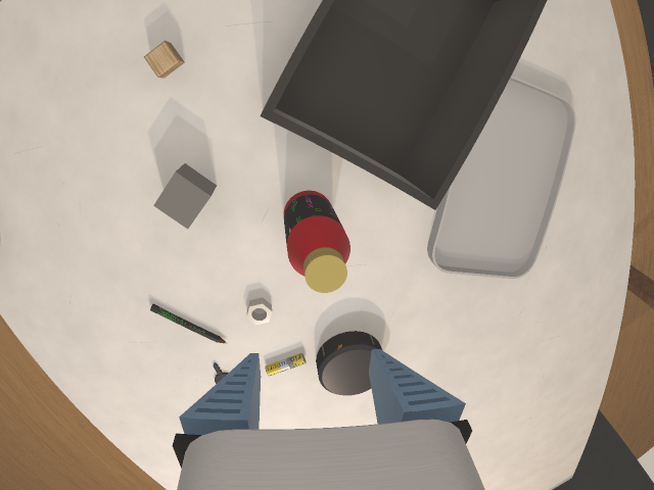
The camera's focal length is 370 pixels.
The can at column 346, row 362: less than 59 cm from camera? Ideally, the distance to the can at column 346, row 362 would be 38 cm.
yes
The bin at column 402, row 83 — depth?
Looks like 33 cm.
